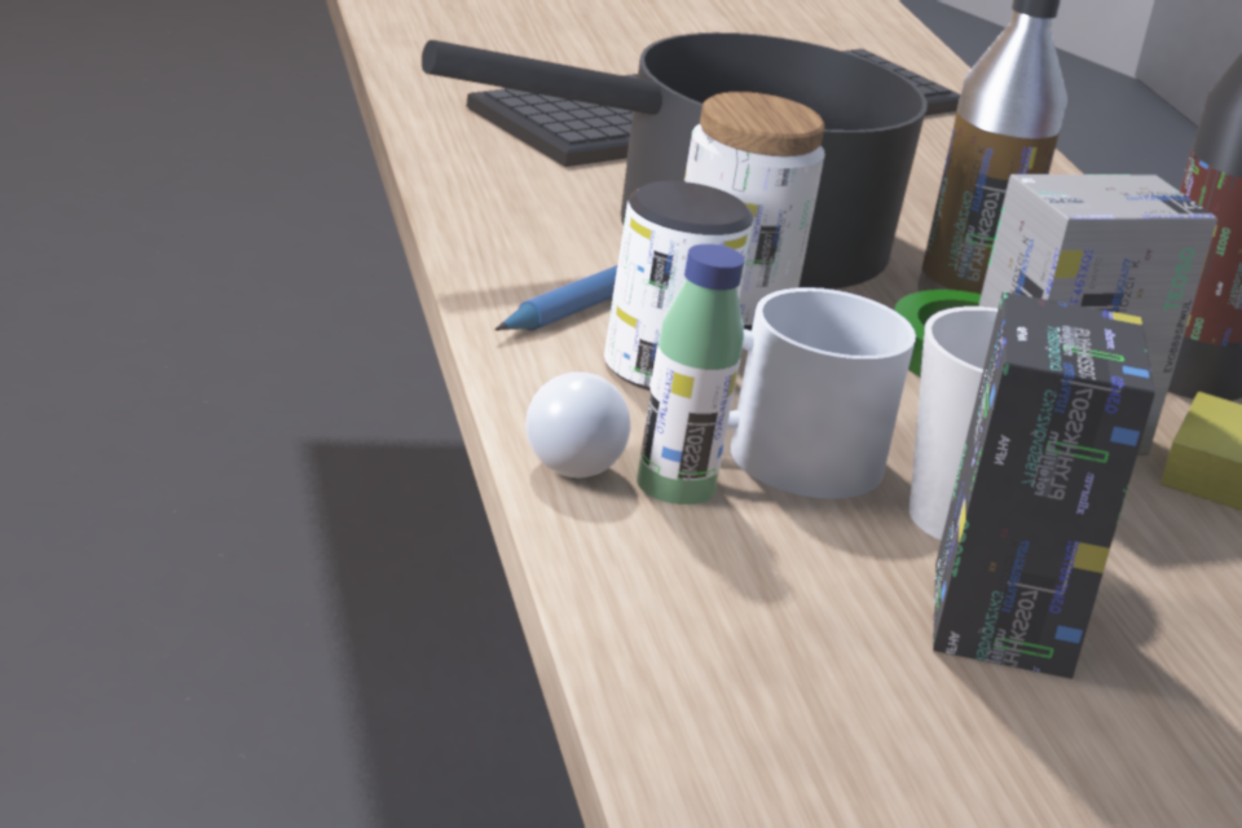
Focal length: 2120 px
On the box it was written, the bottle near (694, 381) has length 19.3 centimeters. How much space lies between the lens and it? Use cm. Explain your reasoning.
Physical span = 19.3 cm (as stated)
Endpoints: (672, 502), (718, 244)
Span in pixels = √((718 − 672)² + (502 − 244)²) = 262 px
Distance = focal length × physical span ÷ span in pixels = 2120 × 19.3 ÷ 262 = 156.2 cm
